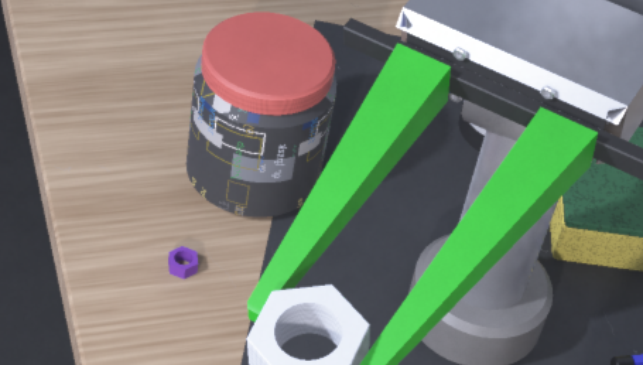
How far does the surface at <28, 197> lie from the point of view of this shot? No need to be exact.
208 cm

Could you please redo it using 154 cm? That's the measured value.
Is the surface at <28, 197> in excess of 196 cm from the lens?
No

